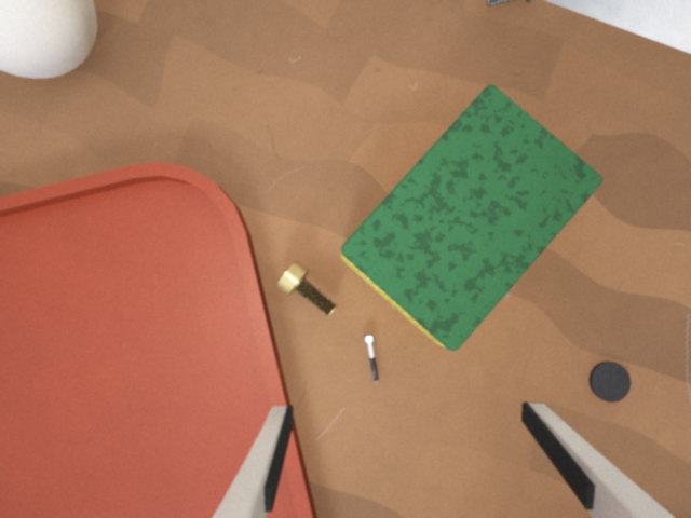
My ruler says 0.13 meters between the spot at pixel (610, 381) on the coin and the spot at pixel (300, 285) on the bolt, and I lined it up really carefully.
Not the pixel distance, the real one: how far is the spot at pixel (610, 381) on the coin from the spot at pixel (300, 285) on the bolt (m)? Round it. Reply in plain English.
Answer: The spot at pixel (610, 381) on the coin and the spot at pixel (300, 285) on the bolt are 0.13 meters apart.
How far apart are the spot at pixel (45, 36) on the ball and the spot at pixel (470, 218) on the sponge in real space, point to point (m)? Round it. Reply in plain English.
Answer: The 3D distance between the spot at pixel (45, 36) on the ball and the spot at pixel (470, 218) on the sponge comes to 0.16 meters.
